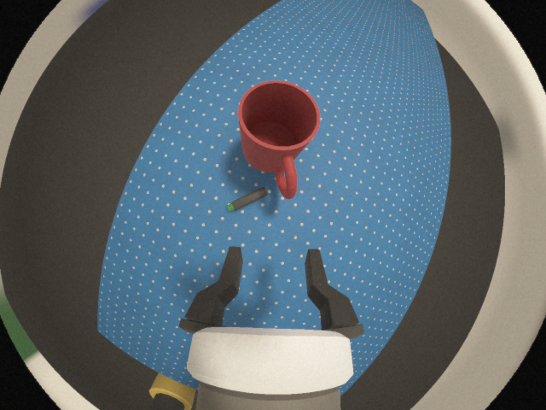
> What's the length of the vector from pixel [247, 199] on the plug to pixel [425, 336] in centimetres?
237.2 centimeters.
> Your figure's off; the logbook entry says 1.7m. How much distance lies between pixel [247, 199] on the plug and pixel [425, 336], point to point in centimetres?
170 centimeters.
